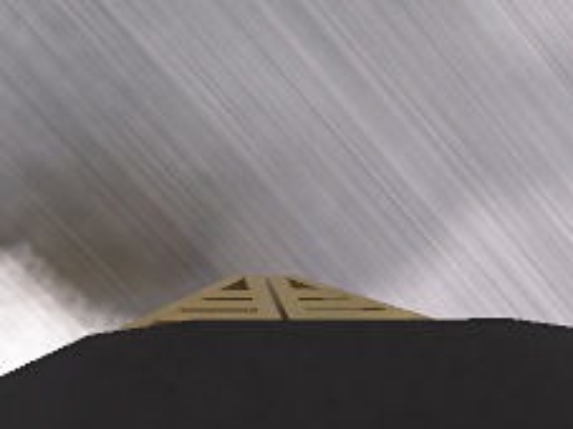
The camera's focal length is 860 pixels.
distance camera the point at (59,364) Depth: 70 mm.
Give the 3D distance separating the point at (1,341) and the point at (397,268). 75 mm
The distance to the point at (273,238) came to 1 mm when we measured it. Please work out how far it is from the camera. It looks closer to 160 mm, so I'd double-check that 1 mm.
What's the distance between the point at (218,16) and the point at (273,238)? 41 mm or so.
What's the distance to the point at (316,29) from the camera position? The point at (316,29) sits about 156 mm away.
